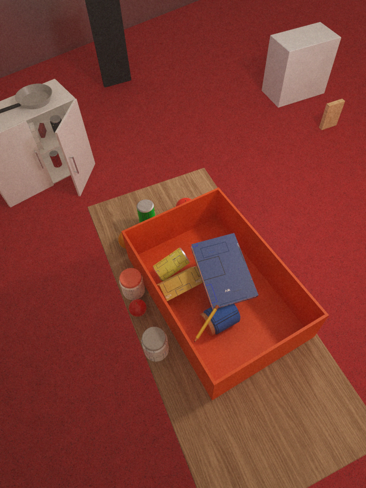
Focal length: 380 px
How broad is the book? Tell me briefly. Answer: The span of the book from edge to edge is 0.16 metres.
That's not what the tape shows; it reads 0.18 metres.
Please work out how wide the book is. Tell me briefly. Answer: The true width of the book is 0.18 metres.
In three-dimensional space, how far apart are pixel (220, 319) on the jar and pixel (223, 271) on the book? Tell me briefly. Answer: Going straight from pixel (220, 319) on the jar to pixel (223, 271) on the book covers 0.18 metres.
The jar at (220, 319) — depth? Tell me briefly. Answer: Measured from the camera, the jar at (220, 319) is 1.4 metres away.
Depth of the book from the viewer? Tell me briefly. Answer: The book has a depth from the camera of 1.44 metres.
